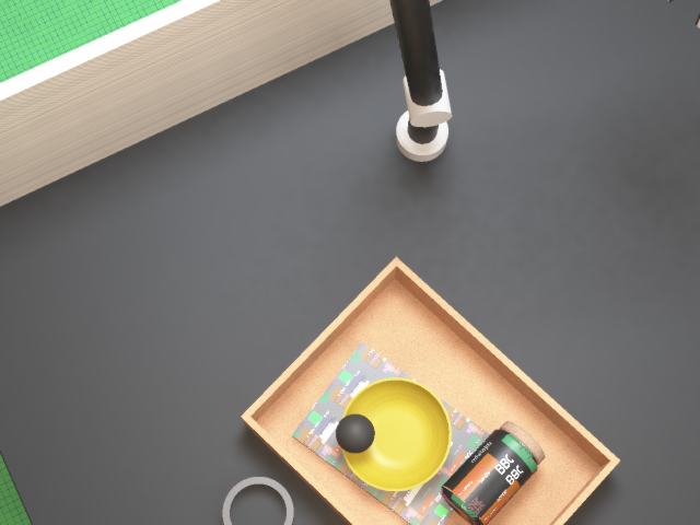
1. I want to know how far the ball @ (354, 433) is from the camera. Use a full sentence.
Relative to the camera, the ball @ (354, 433) sits at a depth of 5.9 ft.
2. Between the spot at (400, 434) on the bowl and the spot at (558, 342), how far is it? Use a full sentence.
As the crow flies, the spot at (400, 434) on the bowl to the spot at (558, 342) is 0.8 ft.
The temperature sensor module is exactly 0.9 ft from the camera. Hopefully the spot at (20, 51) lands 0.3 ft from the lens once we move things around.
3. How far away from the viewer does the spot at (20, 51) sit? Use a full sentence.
The camera sees the spot at (20, 51) at a depth of 9.1 ft.
